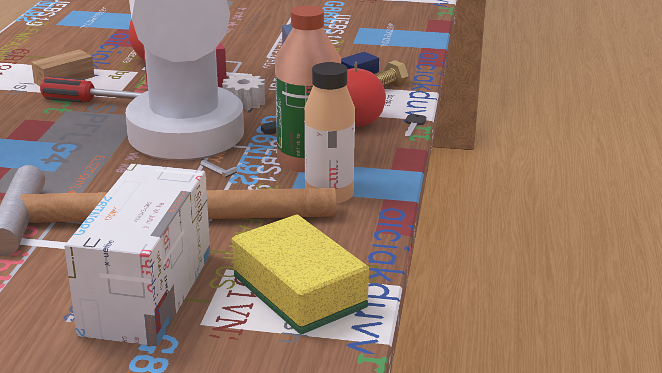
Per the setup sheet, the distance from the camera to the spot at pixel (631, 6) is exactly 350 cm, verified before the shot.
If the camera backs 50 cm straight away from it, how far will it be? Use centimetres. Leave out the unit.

400

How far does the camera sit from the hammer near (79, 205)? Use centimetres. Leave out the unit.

78.8

